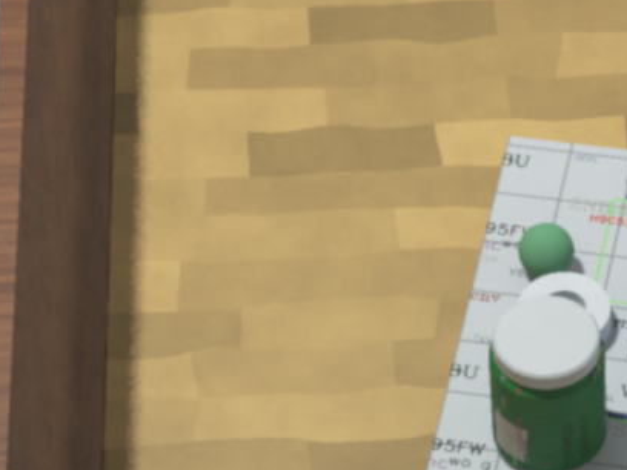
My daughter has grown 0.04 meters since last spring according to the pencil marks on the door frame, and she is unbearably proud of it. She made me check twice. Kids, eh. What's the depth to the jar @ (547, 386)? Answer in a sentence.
It's 3.17 meters away.

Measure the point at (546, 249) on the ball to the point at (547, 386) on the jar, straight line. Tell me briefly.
Around 0.18 meters, point to point.

